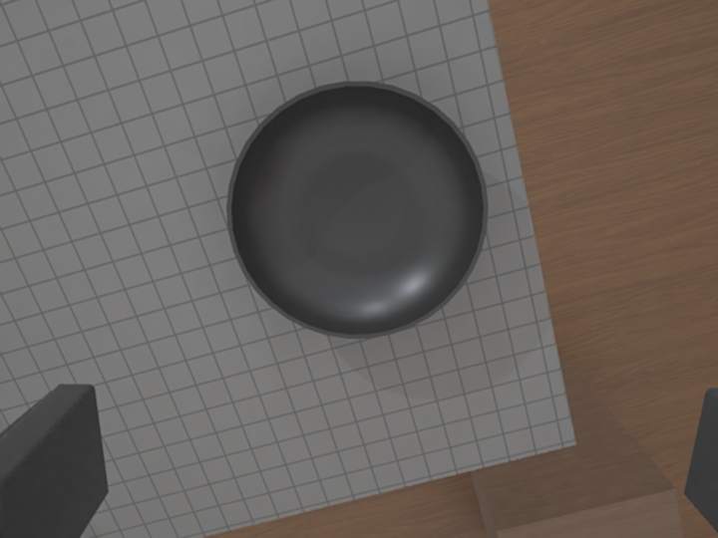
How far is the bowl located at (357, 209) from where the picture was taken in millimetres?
385 millimetres
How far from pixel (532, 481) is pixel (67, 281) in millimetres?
943 millimetres
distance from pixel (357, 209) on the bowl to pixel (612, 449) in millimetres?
941 millimetres
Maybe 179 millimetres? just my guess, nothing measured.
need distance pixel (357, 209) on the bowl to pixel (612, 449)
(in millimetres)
941 millimetres
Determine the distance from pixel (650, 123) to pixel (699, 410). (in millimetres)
808 millimetres
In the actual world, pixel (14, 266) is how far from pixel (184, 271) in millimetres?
123 millimetres
